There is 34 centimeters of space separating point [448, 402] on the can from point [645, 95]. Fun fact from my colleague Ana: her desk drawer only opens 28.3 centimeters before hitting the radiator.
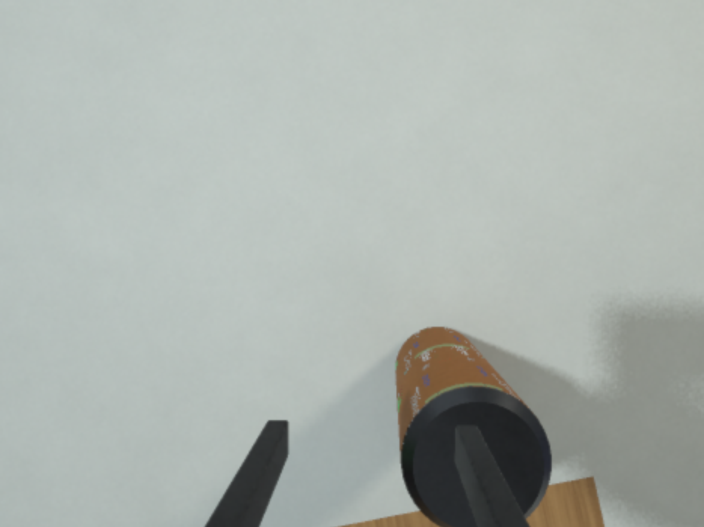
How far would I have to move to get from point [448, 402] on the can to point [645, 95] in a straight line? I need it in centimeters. 34 centimeters
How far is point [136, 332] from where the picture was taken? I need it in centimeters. about 42.6 centimeters
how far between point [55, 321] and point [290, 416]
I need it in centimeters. about 23 centimeters
